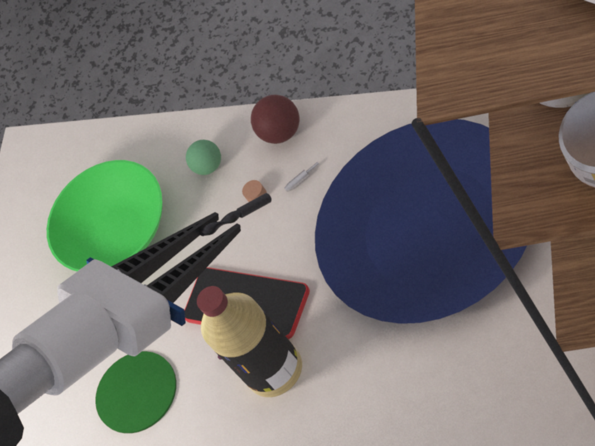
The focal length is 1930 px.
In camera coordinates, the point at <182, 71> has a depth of 3.5 m.
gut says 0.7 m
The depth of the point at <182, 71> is 3.5 m.
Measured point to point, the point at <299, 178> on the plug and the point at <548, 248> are 0.3 m apart.
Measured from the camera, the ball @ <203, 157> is 2.3 m away.
